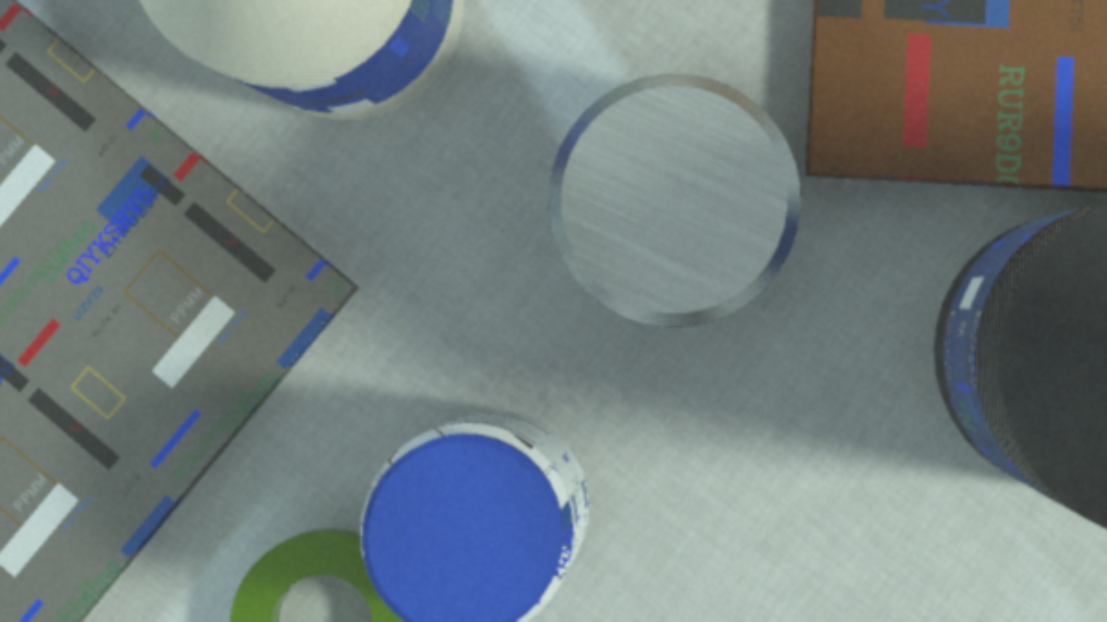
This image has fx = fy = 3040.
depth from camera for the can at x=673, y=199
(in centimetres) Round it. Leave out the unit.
89
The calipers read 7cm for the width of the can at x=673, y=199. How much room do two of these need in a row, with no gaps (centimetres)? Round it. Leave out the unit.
14
